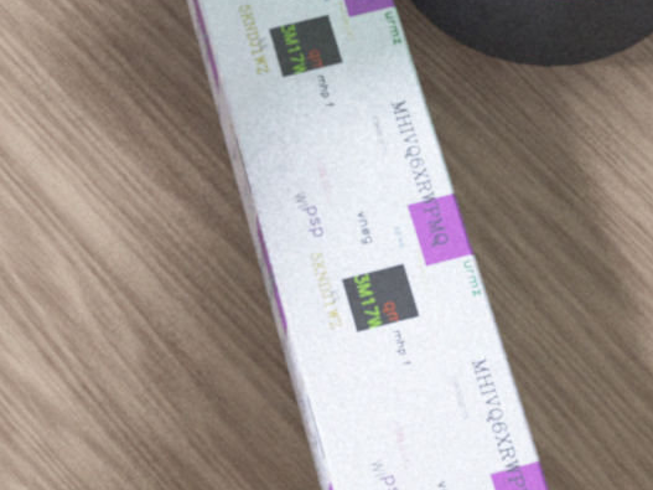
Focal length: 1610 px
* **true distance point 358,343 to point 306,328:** 0.012 m
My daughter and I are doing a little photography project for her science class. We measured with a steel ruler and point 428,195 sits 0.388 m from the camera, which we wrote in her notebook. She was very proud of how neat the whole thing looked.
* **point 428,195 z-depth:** 0.388 m
